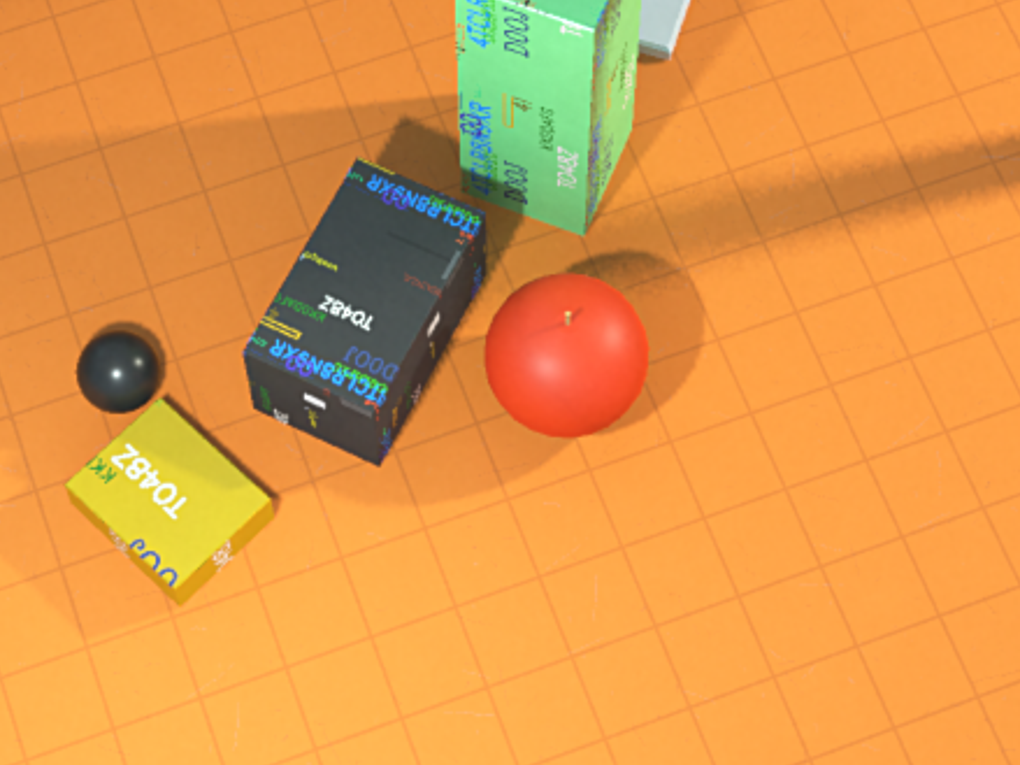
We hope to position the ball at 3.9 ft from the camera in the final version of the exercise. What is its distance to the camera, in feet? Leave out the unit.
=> 4.8
